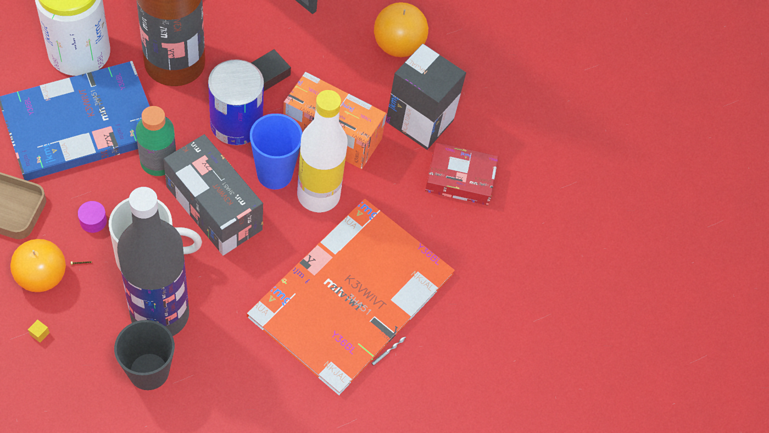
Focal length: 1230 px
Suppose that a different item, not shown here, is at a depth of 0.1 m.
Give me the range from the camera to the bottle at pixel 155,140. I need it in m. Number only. 1.63
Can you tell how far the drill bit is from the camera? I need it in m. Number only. 1.61
